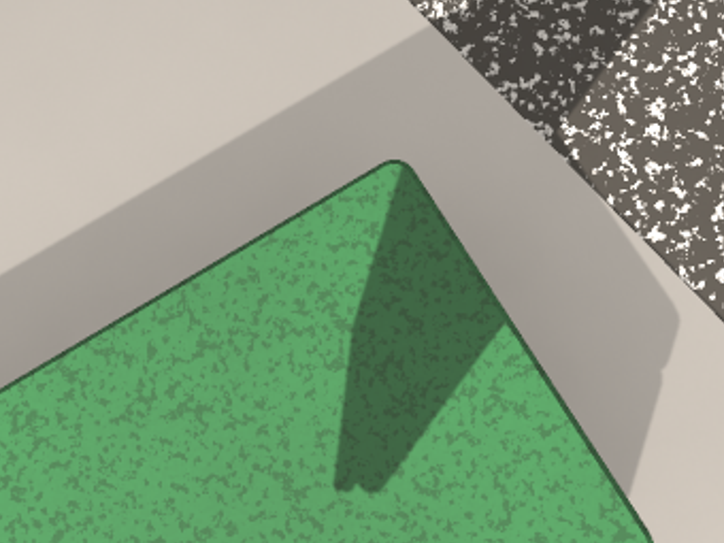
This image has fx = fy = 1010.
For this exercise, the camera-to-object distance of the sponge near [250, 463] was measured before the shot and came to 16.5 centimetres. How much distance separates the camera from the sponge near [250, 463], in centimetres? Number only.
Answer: 16.5
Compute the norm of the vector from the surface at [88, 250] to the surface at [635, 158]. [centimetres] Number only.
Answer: 11.3
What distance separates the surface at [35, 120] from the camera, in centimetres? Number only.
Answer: 21.4
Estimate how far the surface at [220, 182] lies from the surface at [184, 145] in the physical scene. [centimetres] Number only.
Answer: 1.1
